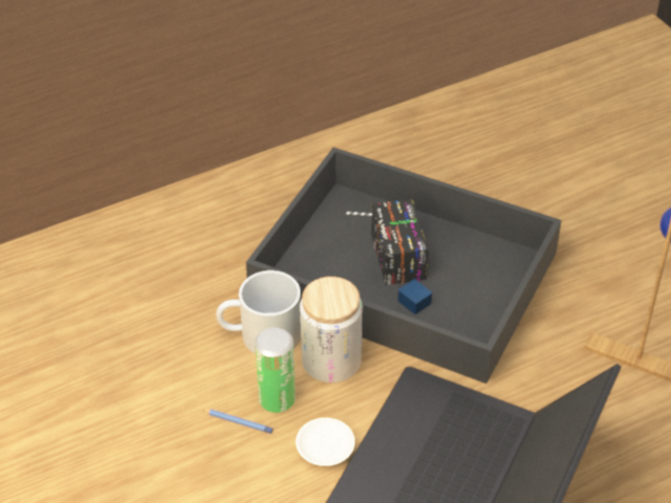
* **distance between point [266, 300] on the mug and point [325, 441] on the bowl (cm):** 26
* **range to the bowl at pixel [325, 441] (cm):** 185
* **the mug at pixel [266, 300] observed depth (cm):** 200
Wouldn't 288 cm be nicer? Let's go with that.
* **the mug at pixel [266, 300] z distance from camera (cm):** 200
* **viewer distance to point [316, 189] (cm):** 215
